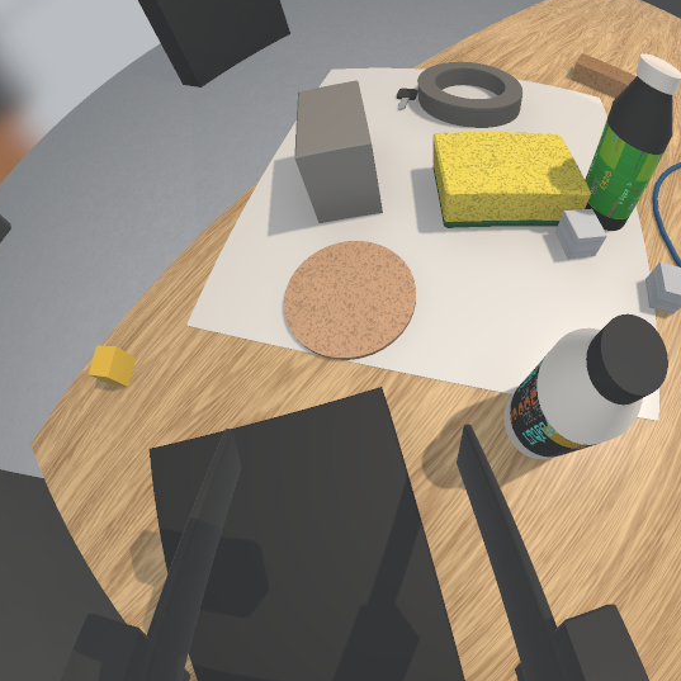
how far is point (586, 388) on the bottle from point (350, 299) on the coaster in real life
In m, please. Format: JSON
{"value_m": 0.166}
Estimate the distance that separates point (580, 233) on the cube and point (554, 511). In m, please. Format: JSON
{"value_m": 0.183}
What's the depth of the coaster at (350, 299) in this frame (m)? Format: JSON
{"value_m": 0.25}
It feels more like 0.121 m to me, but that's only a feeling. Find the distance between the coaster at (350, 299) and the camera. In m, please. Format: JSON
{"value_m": 0.25}
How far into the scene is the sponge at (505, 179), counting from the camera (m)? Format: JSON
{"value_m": 0.225}
